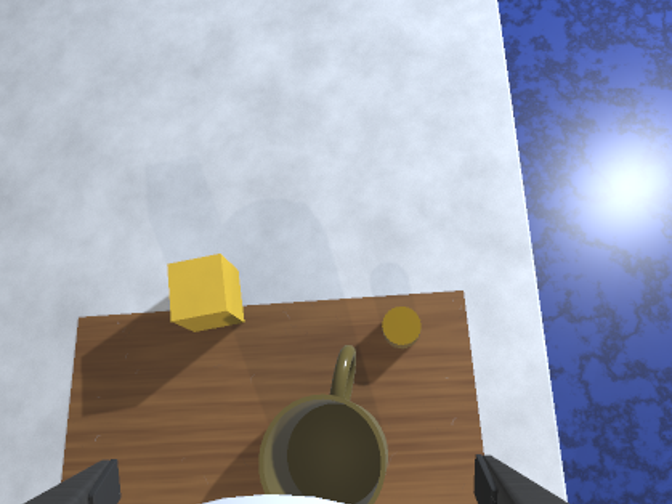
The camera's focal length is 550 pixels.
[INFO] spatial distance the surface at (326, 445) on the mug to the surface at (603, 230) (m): 0.887
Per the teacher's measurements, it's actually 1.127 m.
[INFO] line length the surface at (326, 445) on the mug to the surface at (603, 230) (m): 1.127
